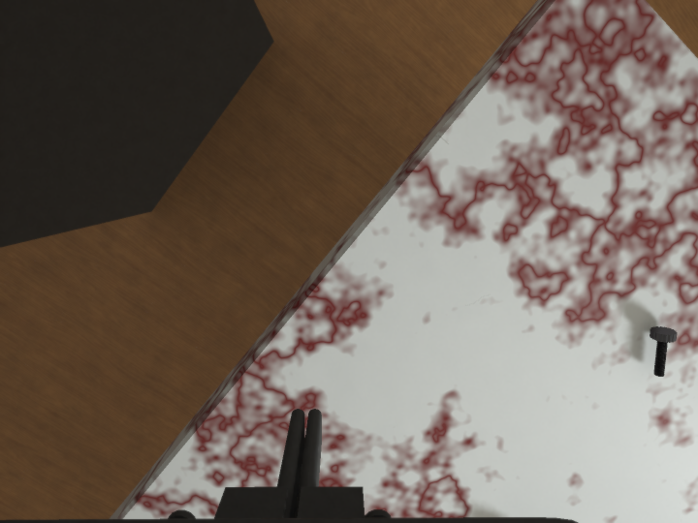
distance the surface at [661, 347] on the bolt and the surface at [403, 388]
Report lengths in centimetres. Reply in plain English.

From the surface at [661, 347] on the bolt to the surface at [403, 388] it is 11.8 cm.

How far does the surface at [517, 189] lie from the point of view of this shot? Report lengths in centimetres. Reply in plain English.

The distance from the camera to the surface at [517, 189] is 16.9 cm.

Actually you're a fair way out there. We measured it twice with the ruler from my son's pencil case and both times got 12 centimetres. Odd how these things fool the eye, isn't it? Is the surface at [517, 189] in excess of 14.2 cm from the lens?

Nope.

